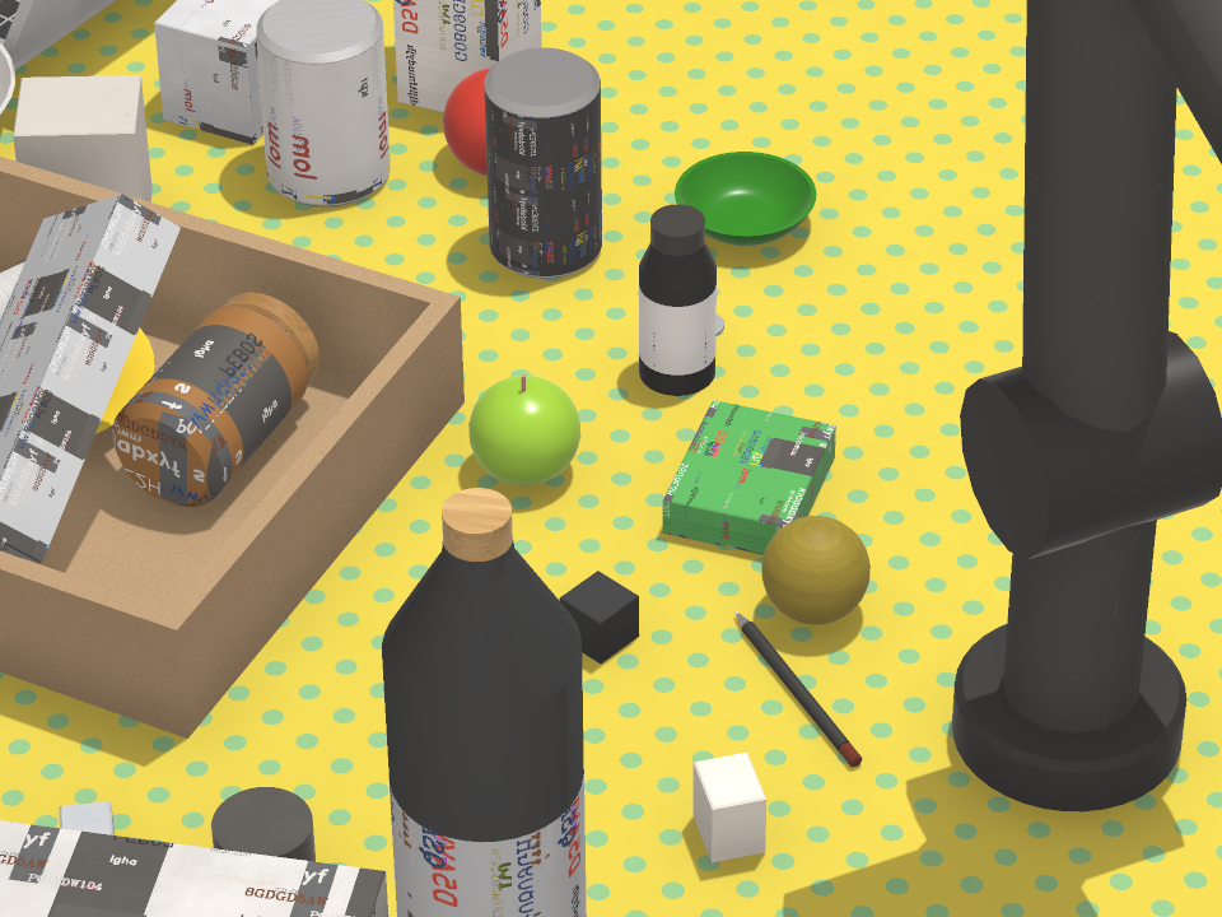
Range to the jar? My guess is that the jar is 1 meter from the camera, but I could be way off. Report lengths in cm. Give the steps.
Actual size ≈ 6.8 cm
Edges: (170, 356), (263, 441)
Size in pixels = √((263 - 170)² + (441 - 356)²) = 126 px
Focal length ≈ 4120 px
Depth = focal length × actual size / size in pixels = 4120 × 6.8 / 126 = 222.3 cm
